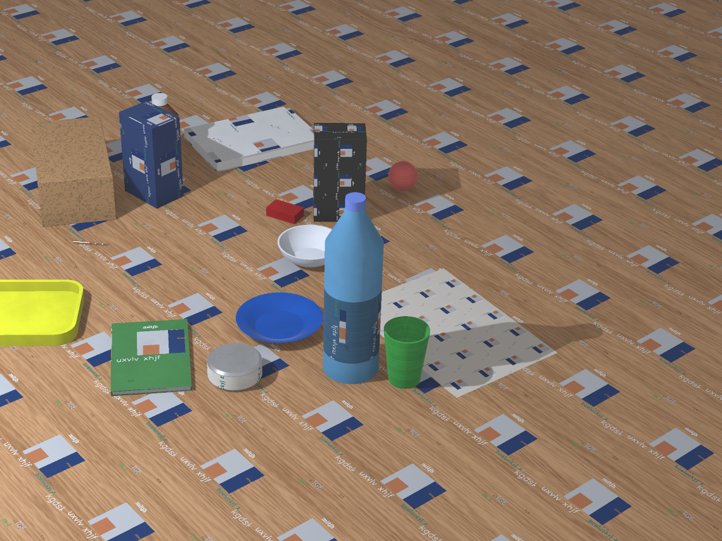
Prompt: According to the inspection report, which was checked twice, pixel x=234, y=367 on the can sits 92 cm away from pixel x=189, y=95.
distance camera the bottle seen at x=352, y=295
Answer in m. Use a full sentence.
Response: The depth of the bottle seen at x=352, y=295 is 1.88 metres.

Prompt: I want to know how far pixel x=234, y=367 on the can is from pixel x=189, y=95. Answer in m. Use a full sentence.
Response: Measured point to point, pixel x=234, y=367 on the can and pixel x=189, y=95 are 0.92 metres apart.

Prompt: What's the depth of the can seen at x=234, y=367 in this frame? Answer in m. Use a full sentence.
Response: In camera coordinates, the can seen at x=234, y=367 has a depth of 1.94 metres.

